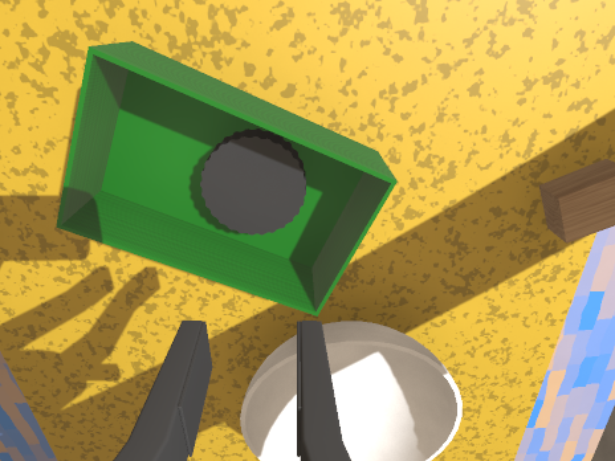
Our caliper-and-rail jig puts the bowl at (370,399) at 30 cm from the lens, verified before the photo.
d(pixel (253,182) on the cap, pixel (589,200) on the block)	18 cm
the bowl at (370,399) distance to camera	30 cm
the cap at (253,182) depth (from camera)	20 cm
